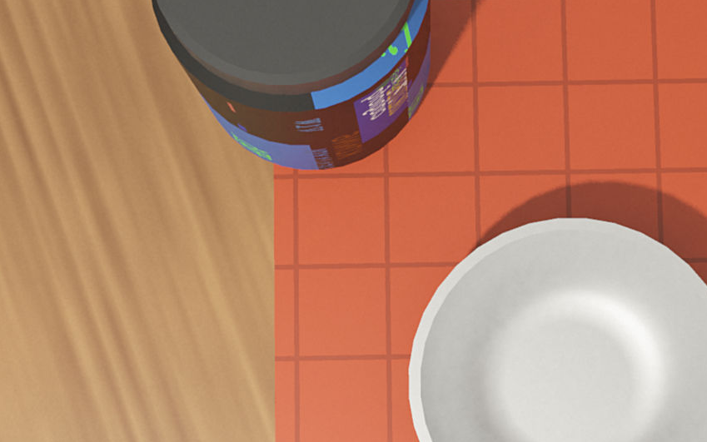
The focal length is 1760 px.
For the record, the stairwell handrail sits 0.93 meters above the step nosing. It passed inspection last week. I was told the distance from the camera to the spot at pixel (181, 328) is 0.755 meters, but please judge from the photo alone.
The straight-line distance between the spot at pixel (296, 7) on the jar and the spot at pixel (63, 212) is 0.14 meters.
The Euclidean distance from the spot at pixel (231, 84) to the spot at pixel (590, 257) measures 0.126 meters.
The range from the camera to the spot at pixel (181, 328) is 0.494 meters.
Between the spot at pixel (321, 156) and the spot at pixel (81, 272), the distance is 0.08 meters.
